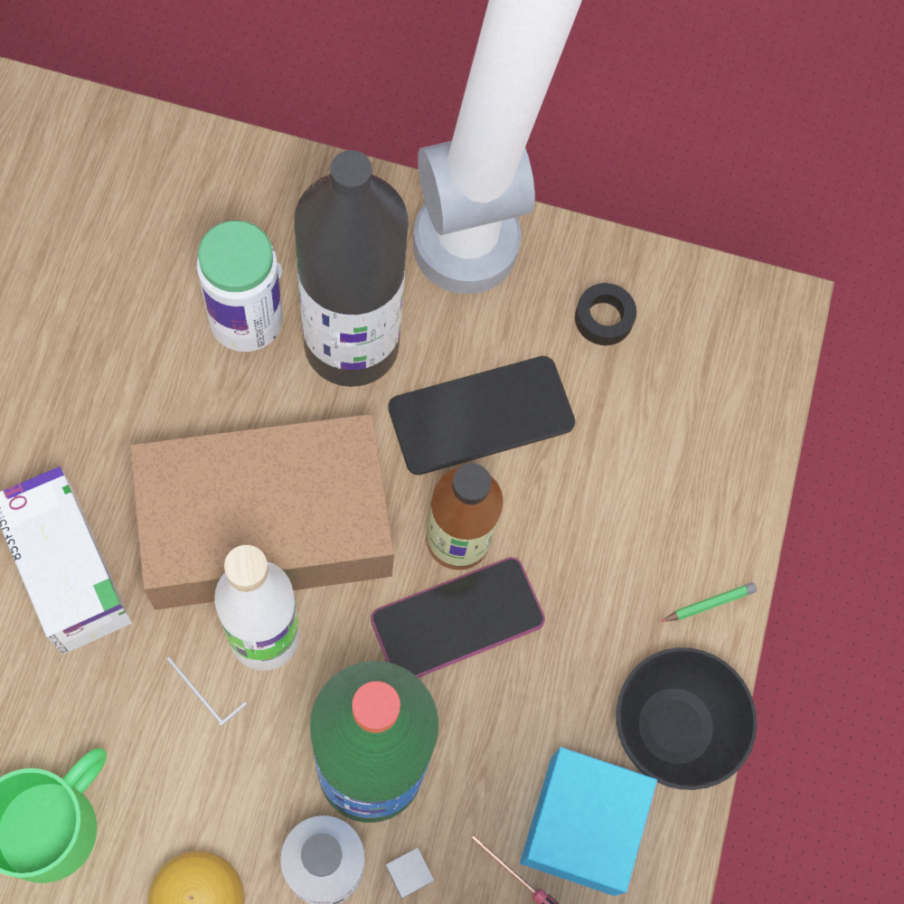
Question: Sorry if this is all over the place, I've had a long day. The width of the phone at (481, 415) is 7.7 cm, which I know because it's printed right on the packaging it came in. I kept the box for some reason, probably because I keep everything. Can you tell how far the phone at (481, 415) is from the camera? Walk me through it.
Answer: Actual span = 7.7 cm, as given
Edge pixels: (470, 375), (492, 453)
Span in the image = √((492 - 470)² + (453 - 375)²) = 81 px
Focal length ≈ 1470 px
Distance = focal length × actual span / span in the image = 1470 × 7.7 / 81 = 139.7 cm
